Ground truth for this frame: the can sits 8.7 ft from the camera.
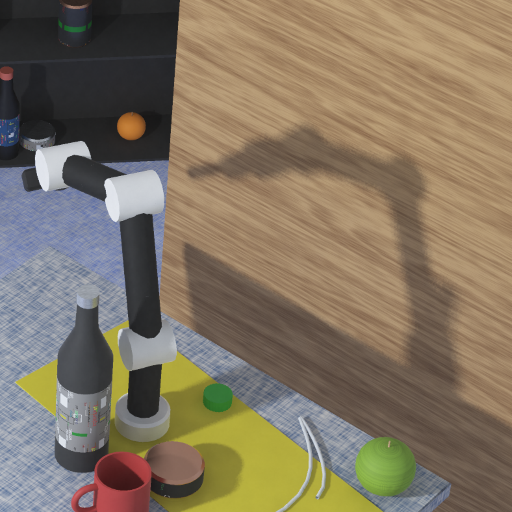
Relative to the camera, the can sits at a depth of 8.7 ft.
